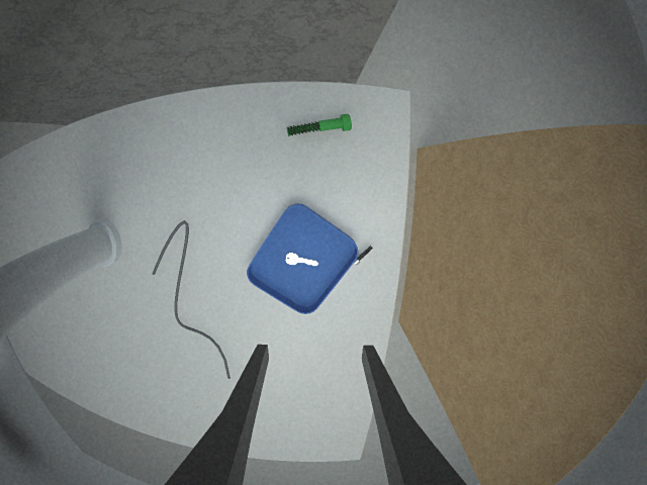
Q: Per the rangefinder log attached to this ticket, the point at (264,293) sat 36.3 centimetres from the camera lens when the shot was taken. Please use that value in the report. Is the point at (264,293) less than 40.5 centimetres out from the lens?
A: yes
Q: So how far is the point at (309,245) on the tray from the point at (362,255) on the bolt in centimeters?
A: 7.2 centimetres
